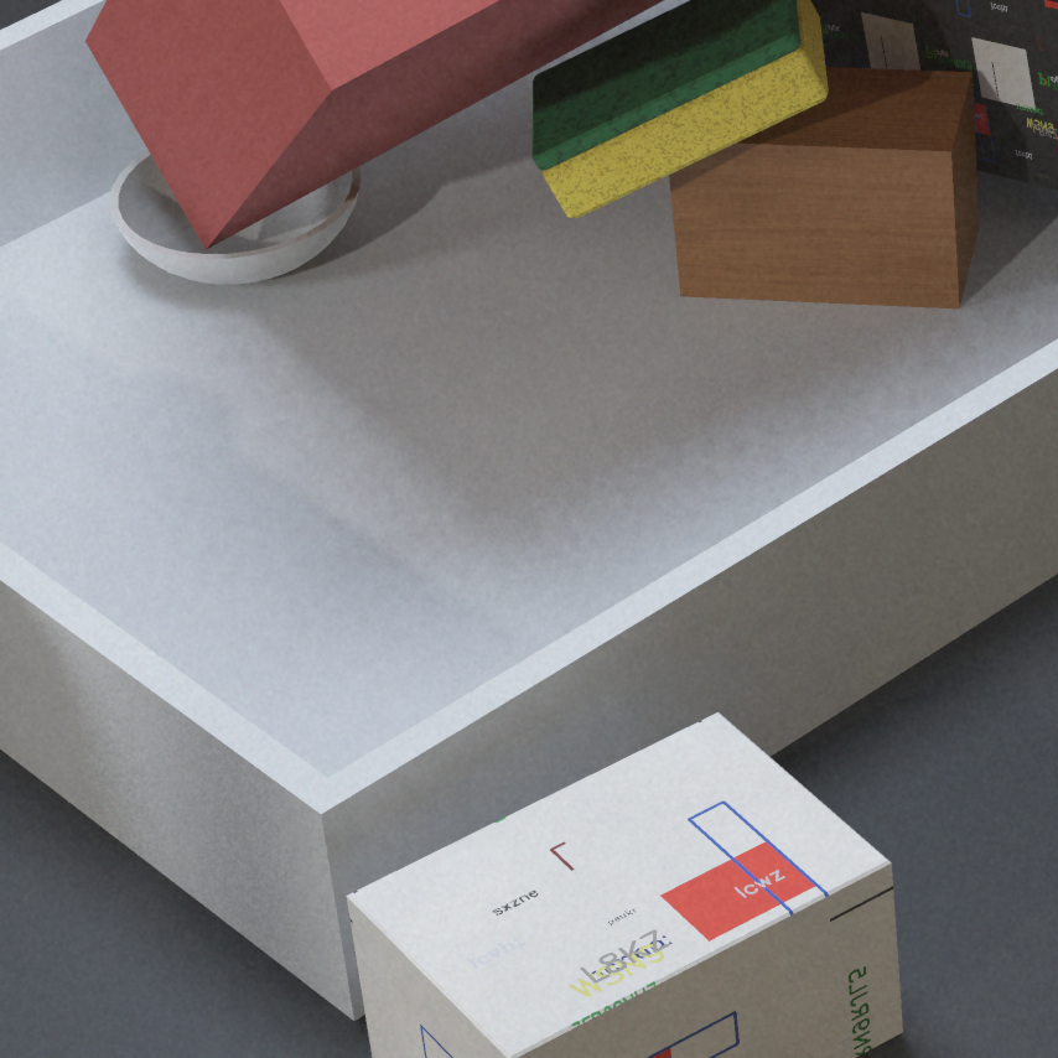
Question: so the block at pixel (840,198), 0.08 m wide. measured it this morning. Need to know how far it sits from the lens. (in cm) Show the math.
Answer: Actual size ≈ 8.0 cm (as stated)
Endpoints: (669, 179), (976, 190)
Size in pixels = √((976 - 669)² + (190 - 179)²) = 307 px
Focal length ≈ 4800 px
Depth = focal length × actual size / size in pixels = 4800 × 8.0 / 307 = 125.1 cm
